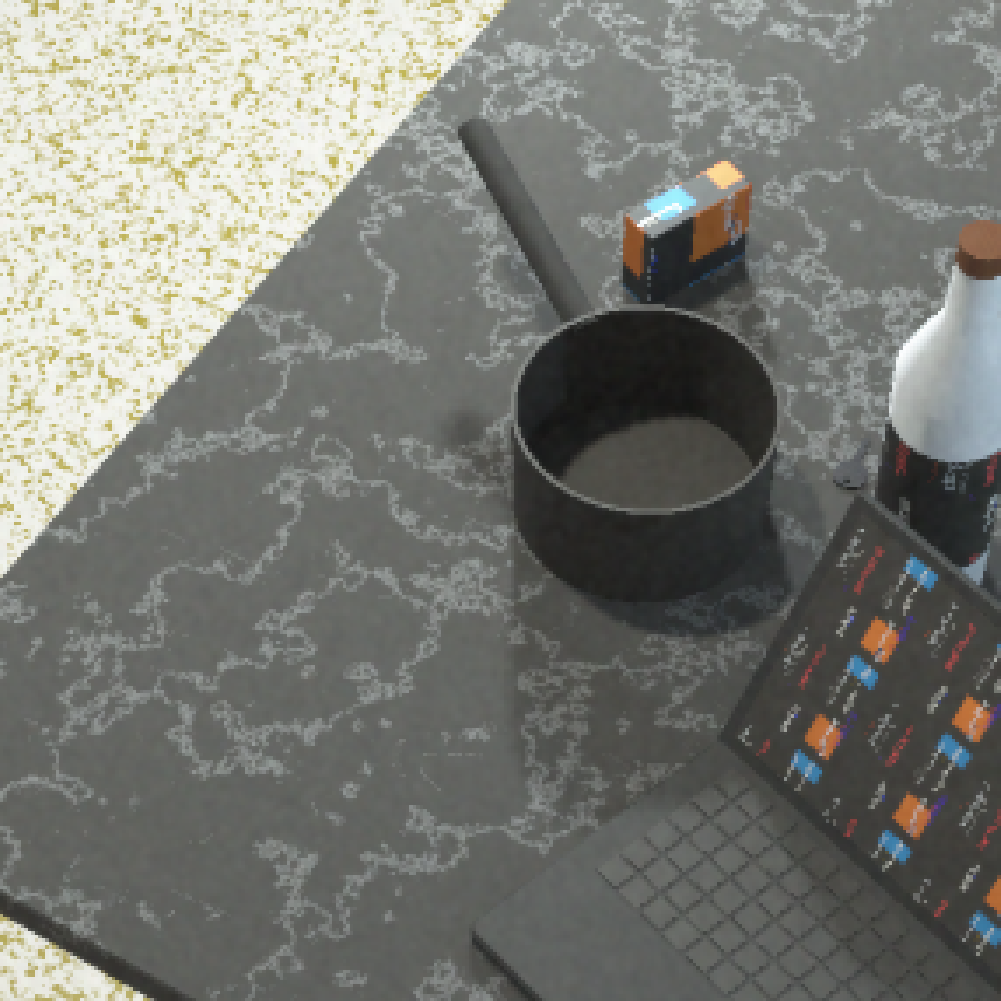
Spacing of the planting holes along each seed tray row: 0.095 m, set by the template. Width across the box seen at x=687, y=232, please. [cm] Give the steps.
Distance ≈ 213.6 cm
Edge pixels: (623, 268), (749, 200)
Size in the image = √((749 − 623)² + (268 − 200)²) = 143 px
Focal length ≈ 3170 px
Physical size = distance × size in the image ÷ focal length = 213.6 × 143 ÷ 3170 = 9.6 cm
